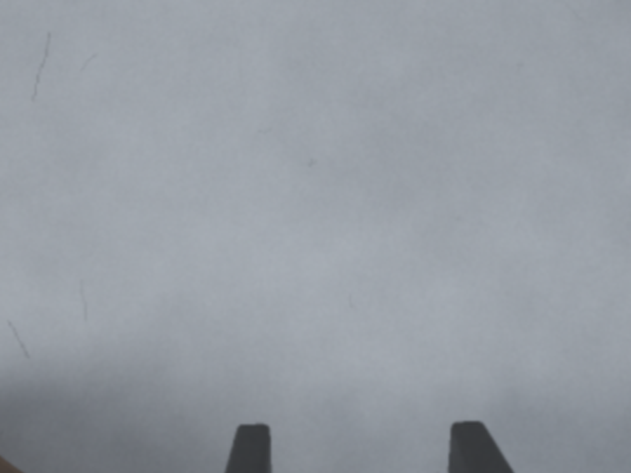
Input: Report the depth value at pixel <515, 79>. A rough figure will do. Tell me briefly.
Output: 19 cm.
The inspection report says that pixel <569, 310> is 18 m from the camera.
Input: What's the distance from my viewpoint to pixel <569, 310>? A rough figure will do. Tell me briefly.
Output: About 18 cm, going by the photo. Is 18 m a typo?
